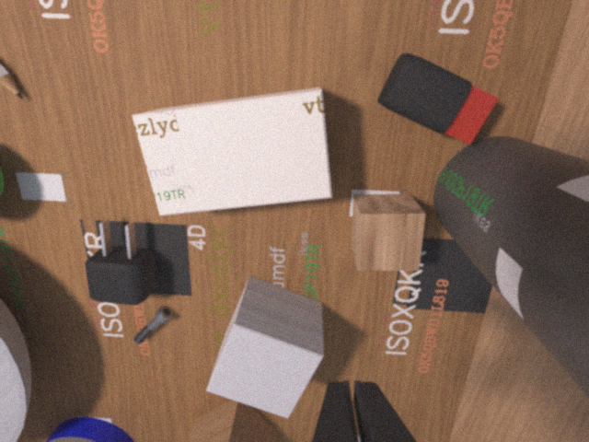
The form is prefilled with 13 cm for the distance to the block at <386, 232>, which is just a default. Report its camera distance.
16 cm

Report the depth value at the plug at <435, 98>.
14.6 cm

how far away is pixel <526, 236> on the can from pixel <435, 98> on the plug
6.9 cm

